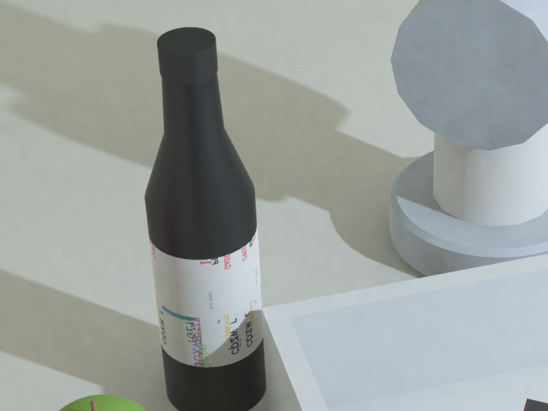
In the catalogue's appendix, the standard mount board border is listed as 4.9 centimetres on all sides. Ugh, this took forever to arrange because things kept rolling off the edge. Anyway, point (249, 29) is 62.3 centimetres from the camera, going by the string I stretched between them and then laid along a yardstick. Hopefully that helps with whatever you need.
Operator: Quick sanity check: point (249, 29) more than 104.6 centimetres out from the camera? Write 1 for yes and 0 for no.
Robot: 0
